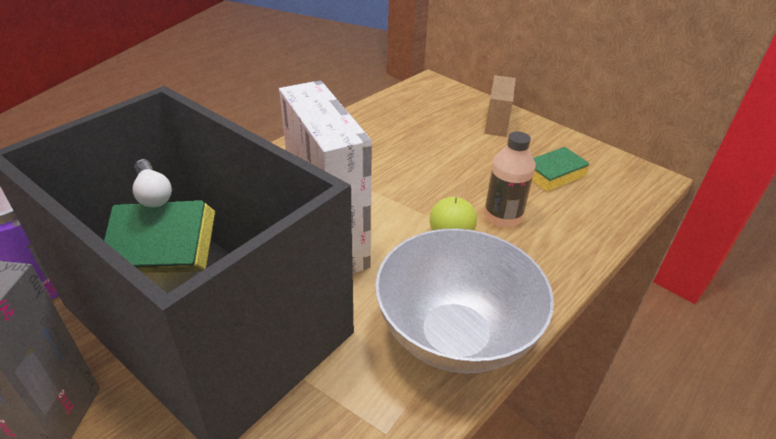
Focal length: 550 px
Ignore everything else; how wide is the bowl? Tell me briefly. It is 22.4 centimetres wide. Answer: 22.4 centimetres
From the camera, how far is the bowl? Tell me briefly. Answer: 79.8 centimetres from the camera.
